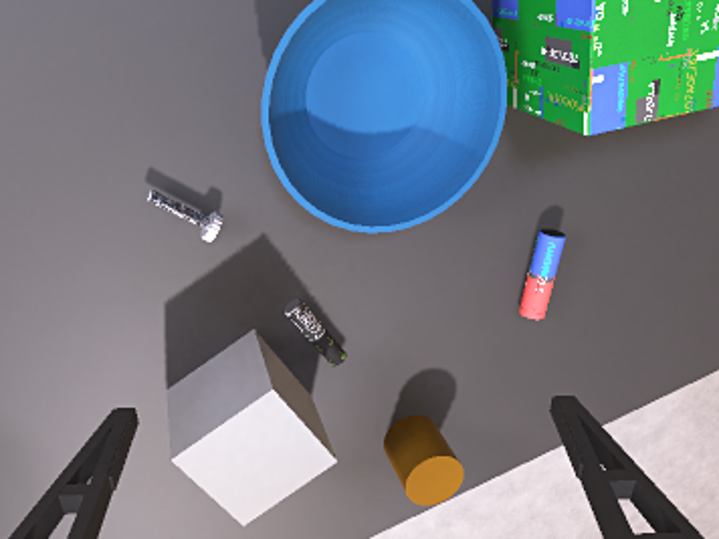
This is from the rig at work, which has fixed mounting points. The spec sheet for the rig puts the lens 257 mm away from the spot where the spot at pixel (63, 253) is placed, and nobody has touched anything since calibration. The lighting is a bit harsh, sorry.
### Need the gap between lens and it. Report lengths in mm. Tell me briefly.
From what you told me, 257 mm.

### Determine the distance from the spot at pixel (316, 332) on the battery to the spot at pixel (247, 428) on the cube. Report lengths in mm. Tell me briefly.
56 mm

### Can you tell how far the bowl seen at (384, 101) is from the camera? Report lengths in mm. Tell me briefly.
Depth: 267 mm.

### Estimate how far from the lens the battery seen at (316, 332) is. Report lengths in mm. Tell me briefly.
The camera is 294 mm from the battery seen at (316, 332).

